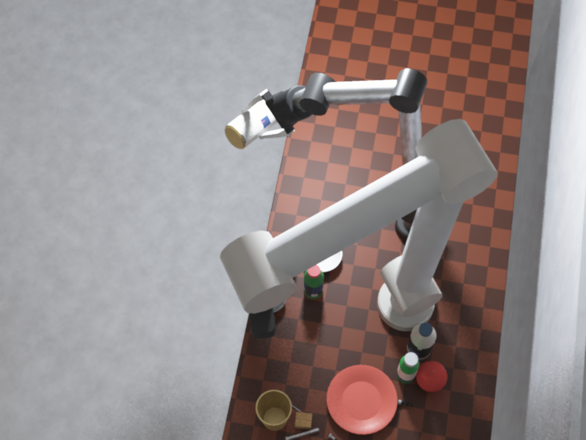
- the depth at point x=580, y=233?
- In camera coordinates, point x=580, y=233 has a depth of 212 centimeters.
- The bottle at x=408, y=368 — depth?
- The camera is separated from the bottle at x=408, y=368 by 220 centimeters.
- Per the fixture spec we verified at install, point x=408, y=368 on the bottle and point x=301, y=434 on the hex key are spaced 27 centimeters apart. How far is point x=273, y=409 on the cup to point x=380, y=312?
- The segment joining point x=273, y=409 on the cup and point x=380, y=312 has a length of 32 centimeters.
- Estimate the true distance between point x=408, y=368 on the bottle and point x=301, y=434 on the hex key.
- Point x=408, y=368 on the bottle and point x=301, y=434 on the hex key are 27 centimeters apart.
